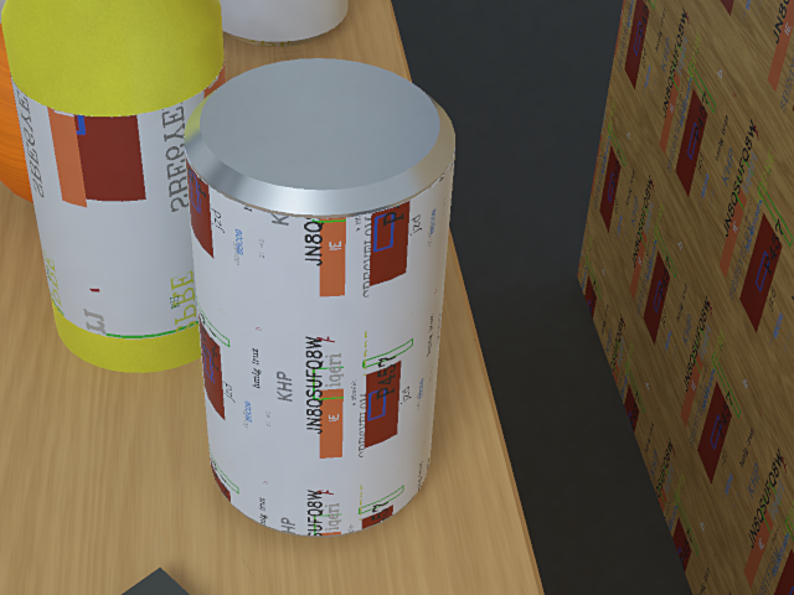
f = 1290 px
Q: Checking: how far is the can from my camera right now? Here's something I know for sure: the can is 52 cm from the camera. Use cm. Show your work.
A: Depth ≈ 52.0 cm (as stated)
No estimate is needed, so the answer is 52.0 cm.
